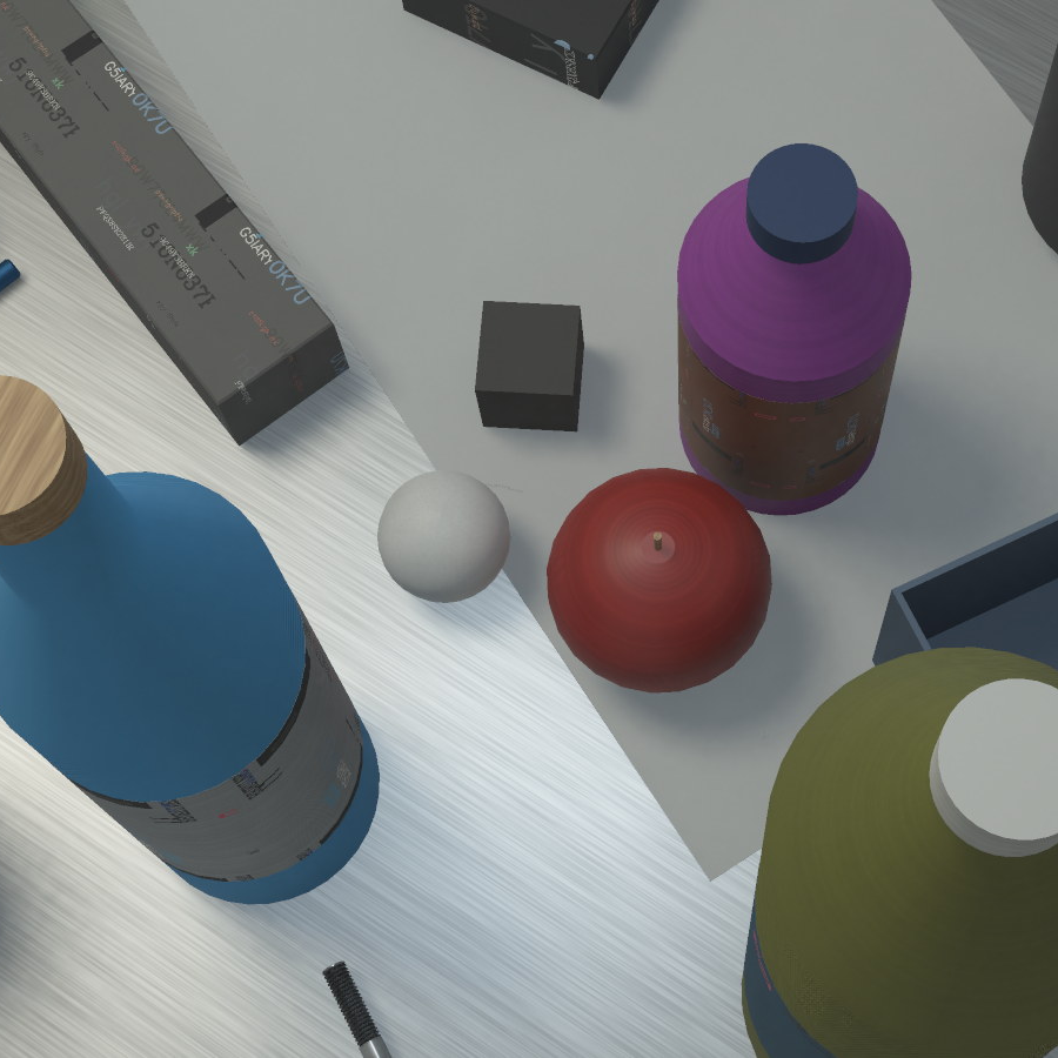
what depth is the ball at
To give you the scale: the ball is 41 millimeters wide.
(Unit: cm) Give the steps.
Real size ≈ 4.1 cm (as stated)
Edges: (397, 583), (489, 490)
Size in the image = √((489 - 397)² + (583 - 490)²) = 131 px
Focal length ≈ 2270 px
Depth = focal length · real size / size in the image = 2270 · 4.1 / 131 = 71.0 cm
